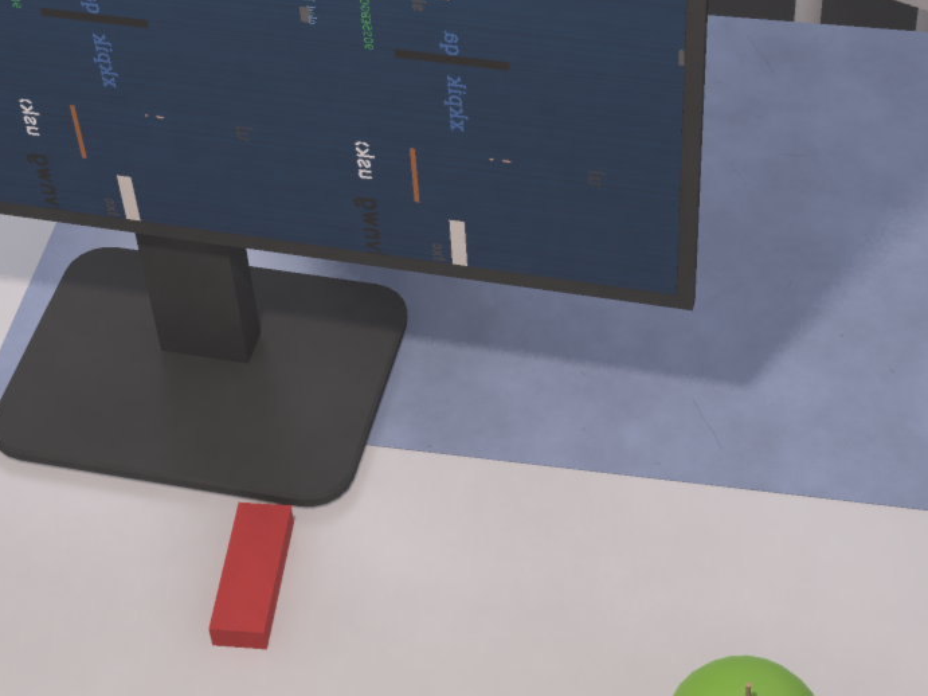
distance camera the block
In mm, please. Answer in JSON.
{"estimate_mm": 1160}
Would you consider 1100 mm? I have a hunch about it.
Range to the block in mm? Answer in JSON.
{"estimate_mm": 1160}
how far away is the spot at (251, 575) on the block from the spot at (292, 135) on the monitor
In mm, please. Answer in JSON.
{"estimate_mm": 241}
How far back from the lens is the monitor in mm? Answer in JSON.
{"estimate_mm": 1110}
